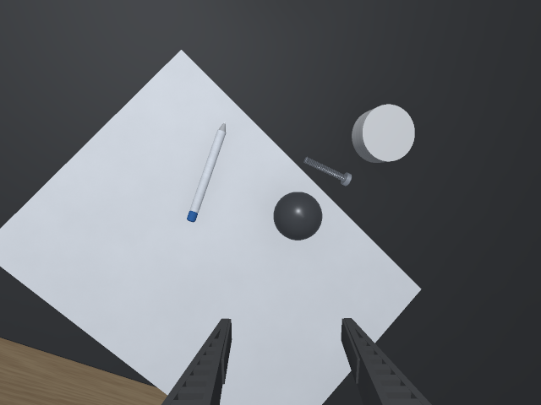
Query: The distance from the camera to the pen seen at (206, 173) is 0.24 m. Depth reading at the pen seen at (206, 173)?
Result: 0.24 m
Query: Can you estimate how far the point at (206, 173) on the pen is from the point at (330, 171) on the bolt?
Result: 0.09 m
